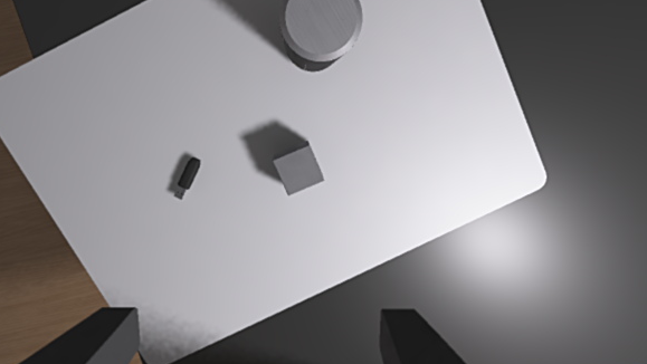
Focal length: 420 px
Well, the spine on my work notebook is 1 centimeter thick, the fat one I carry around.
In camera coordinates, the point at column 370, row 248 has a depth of 43.6 centimeters.
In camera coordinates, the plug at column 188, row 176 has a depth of 39.7 centimeters.
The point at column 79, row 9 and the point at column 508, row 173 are 43.9 centimeters apart.
